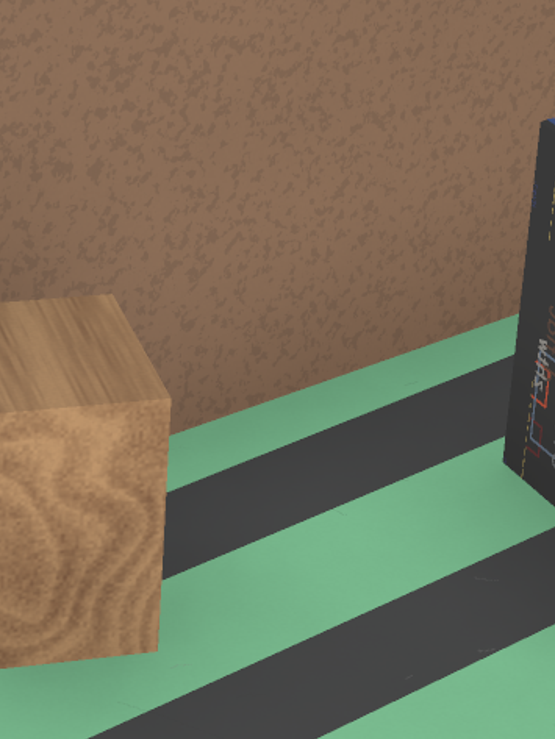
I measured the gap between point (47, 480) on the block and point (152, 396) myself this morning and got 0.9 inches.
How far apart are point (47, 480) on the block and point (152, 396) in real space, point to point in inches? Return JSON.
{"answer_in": 0.9}
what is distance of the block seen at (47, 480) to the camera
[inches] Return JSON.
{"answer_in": 20.8}
